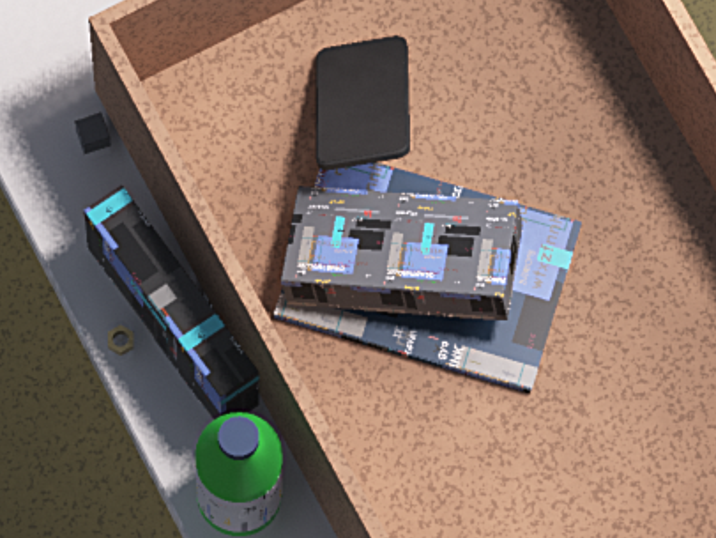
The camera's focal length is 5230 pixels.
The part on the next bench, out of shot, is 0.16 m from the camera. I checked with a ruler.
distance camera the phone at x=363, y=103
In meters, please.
4.02

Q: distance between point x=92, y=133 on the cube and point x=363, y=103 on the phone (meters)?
0.21

